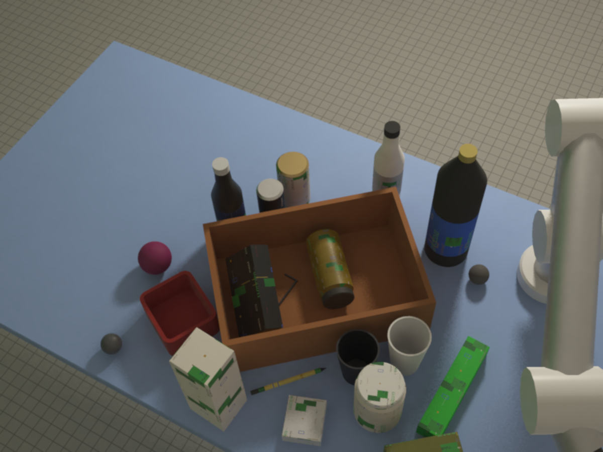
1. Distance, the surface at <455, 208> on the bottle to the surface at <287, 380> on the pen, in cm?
Roughly 43.4 cm
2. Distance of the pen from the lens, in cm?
Roughly 138.6 cm
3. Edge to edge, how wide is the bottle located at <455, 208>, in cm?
Roughly 8.3 cm
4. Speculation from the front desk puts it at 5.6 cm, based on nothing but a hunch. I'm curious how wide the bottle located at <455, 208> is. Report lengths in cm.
Roughly 8.3 cm
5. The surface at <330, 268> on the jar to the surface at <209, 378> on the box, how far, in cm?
Roughly 36.6 cm
